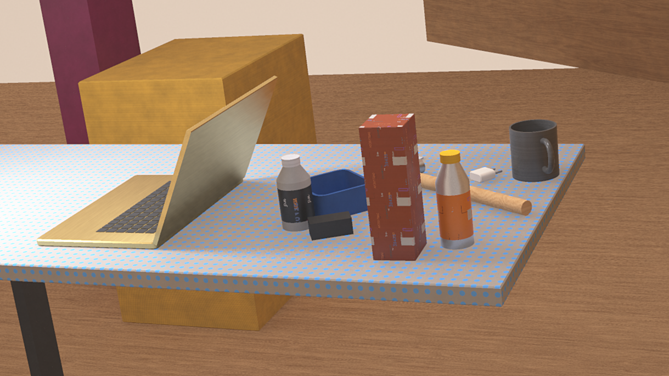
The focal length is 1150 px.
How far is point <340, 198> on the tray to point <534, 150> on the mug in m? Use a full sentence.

Going straight from point <340, 198> on the tray to point <534, 150> on the mug covers 0.34 m.

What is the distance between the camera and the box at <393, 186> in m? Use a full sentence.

Along the camera's viewing axis, the box at <393, 186> is 1.66 m out.

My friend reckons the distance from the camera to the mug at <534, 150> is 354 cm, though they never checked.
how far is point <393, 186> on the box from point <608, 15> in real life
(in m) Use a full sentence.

Measured in 3D, the distance from point <393, 186> on the box to point <608, 15> is 4.55 m.

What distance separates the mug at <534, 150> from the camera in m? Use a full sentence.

The depth of the mug at <534, 150> is 1.95 m.

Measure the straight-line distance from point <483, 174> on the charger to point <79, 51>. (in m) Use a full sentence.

A straight line from point <483, 174> on the charger to point <79, 51> would be 2.12 m long.

